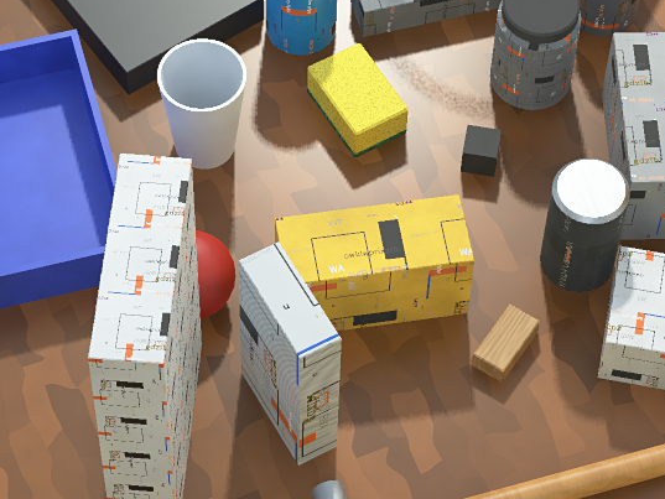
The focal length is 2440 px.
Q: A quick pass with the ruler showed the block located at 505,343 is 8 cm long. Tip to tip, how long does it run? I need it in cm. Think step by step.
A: Real size ≈ 8.0 cm (from the question)
Answer: 8.0 cm
